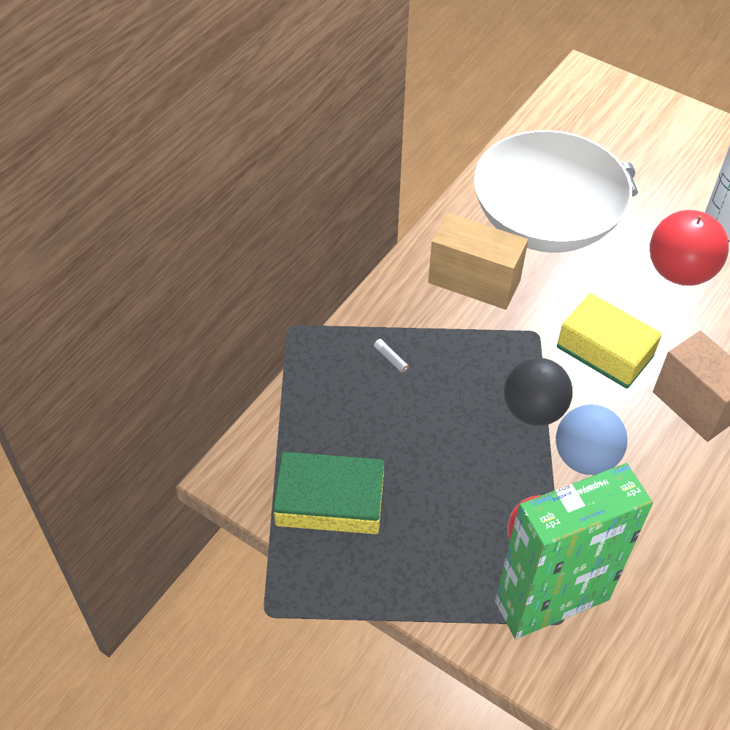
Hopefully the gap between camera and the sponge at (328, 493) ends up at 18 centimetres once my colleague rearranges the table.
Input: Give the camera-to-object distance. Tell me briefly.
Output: Depth: 100 centimetres.
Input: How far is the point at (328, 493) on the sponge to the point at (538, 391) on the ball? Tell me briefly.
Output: I'd say 22 centimetres.
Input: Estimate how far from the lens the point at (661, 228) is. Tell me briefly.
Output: I'd say 117 centimetres.
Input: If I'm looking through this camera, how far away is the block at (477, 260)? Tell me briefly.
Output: Looks like 114 centimetres.
